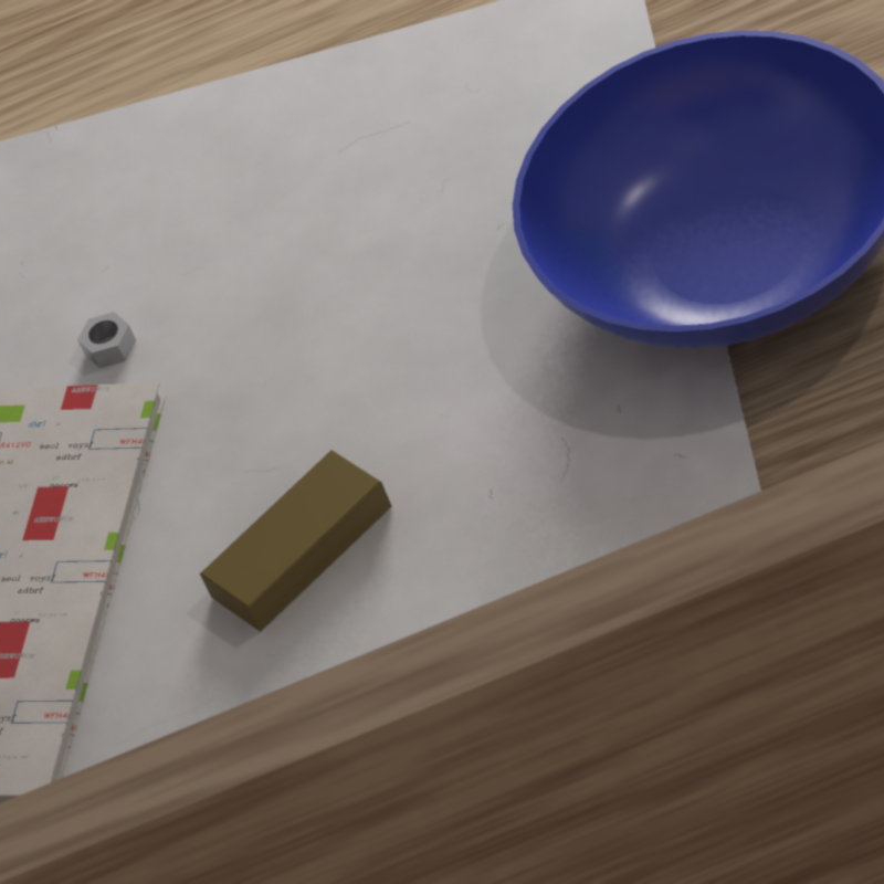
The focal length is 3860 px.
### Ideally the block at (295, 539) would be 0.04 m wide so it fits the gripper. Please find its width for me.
0.03 m

